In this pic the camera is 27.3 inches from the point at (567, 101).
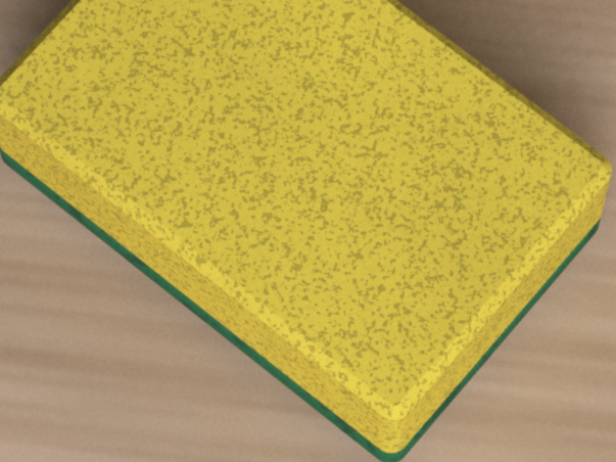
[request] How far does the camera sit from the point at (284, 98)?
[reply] approximately 25.8 inches
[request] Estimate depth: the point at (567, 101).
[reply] 27.3 inches
